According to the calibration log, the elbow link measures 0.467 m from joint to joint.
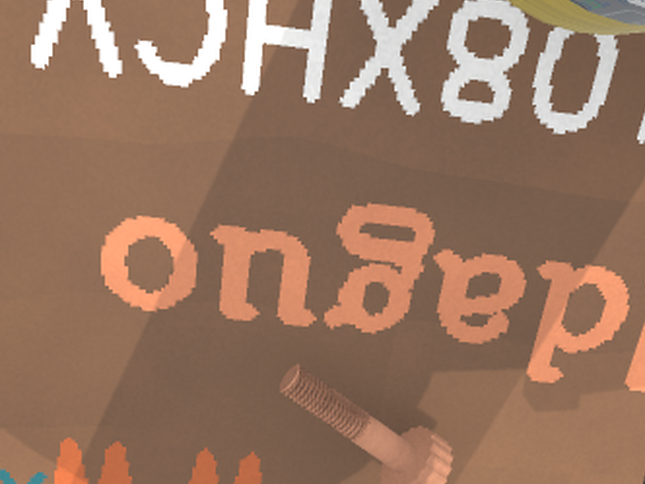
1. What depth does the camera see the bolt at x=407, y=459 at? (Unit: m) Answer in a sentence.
Measured from the camera, the bolt at x=407, y=459 is 0.108 m away.
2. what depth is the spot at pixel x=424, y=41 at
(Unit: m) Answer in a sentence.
The depth of the spot at pixel x=424, y=41 is 0.101 m.
